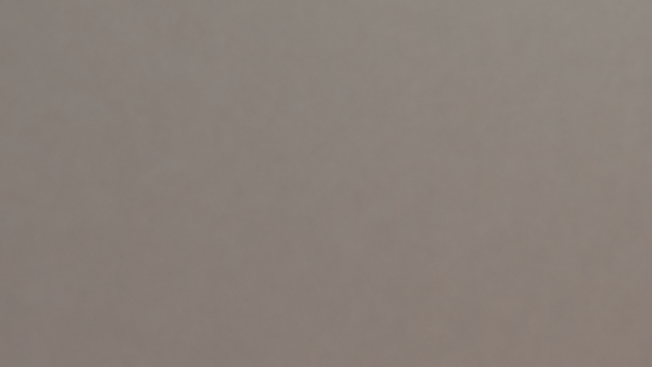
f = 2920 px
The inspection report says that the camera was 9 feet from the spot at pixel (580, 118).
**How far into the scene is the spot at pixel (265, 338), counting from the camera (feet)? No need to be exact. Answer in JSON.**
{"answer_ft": 7}

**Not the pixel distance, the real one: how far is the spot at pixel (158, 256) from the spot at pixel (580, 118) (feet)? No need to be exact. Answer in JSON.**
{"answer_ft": 3}

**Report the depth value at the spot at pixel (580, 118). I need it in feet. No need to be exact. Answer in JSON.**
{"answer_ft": 9}

